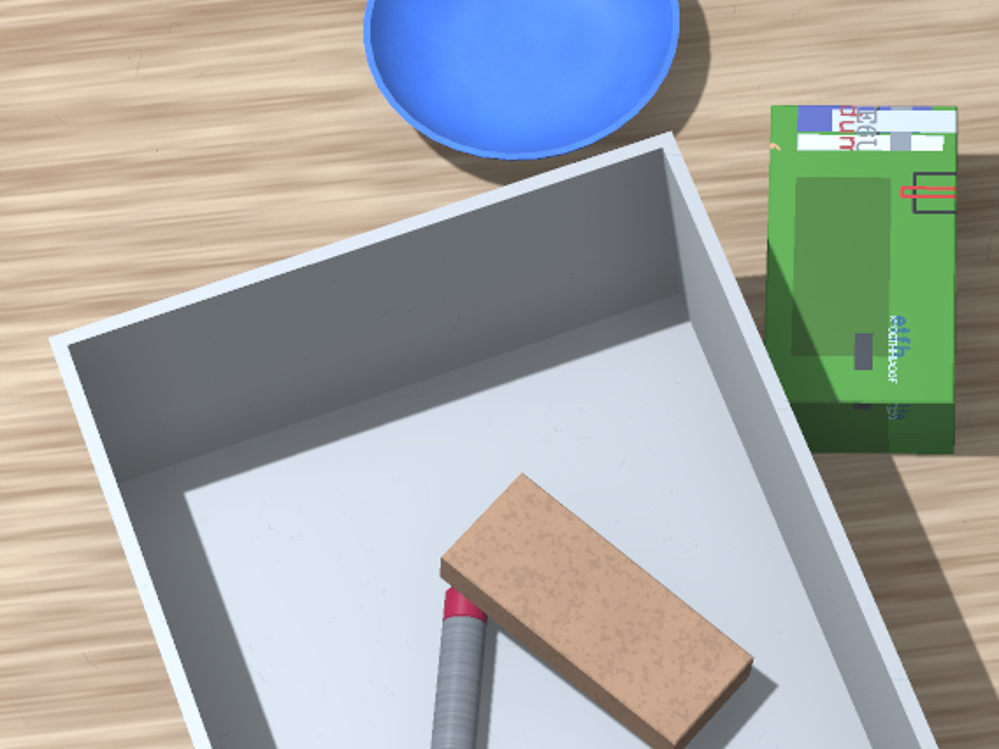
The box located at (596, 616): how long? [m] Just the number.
0.13

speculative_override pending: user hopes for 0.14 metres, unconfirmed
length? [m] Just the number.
0.13

